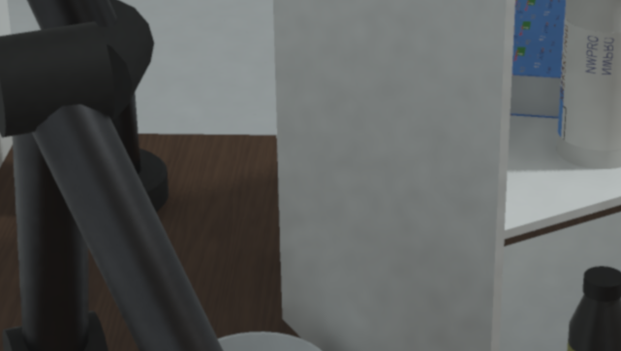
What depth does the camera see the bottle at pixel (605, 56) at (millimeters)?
The depth is 1035 mm.
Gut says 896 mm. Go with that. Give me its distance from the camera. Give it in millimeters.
I'd estimate 1035 mm.
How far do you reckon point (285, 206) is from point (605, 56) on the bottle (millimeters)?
They're about 356 mm apart.
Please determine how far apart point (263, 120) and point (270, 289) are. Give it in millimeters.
About 1873 mm, straight-line.
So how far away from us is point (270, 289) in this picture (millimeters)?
Its depth is about 1400 mm.
